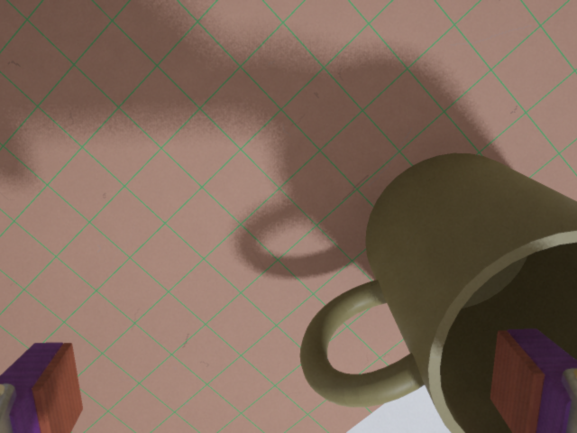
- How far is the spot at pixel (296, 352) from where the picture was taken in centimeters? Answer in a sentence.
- The z-distance from the camera to the spot at pixel (296, 352) is 24.3 cm.
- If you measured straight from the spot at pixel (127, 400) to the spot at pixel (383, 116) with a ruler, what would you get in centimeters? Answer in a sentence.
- From the spot at pixel (127, 400) to the spot at pixel (383, 116) it is 17.8 cm.
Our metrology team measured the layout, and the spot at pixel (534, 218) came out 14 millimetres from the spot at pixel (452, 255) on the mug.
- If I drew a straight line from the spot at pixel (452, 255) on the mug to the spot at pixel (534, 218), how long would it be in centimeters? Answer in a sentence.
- Measured point to point, the spot at pixel (452, 255) on the mug and the spot at pixel (534, 218) are 1.4 cm apart.
